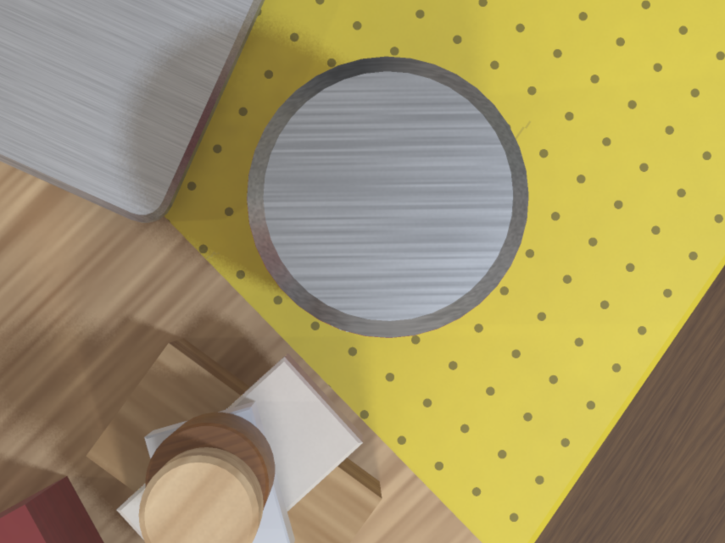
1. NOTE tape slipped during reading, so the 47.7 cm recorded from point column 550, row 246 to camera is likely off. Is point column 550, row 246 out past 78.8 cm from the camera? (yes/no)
no
